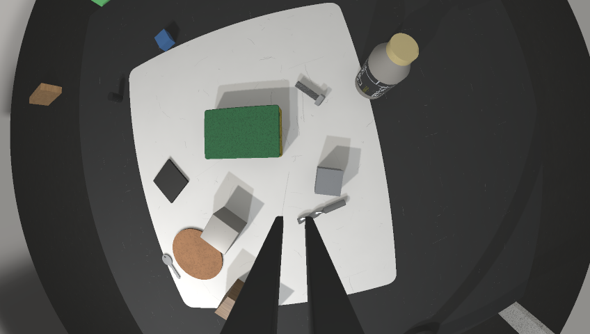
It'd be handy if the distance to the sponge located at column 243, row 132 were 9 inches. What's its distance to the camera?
about 11.2 inches
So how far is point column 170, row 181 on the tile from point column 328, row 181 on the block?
about 9.8 inches
